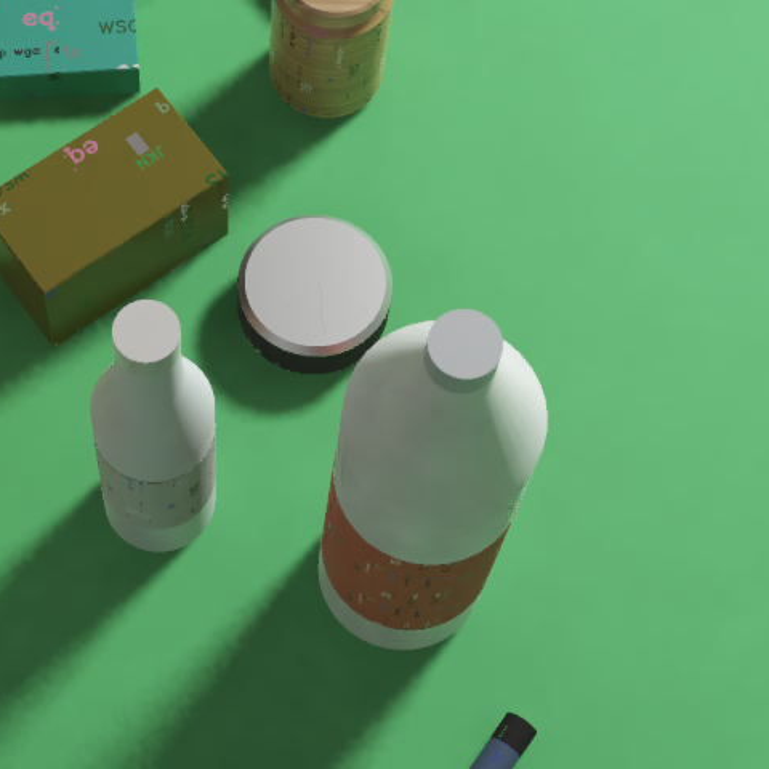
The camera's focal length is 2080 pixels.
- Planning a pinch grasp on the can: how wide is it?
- roughly 8.4 cm
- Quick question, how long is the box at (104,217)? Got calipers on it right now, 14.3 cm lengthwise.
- The stated value is 14.3 cm.
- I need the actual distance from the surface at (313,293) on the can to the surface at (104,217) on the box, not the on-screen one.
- Straight line: 12.9 cm.
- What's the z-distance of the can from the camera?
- That's 120.3 cm.
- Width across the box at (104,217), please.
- 9.8 cm wide.
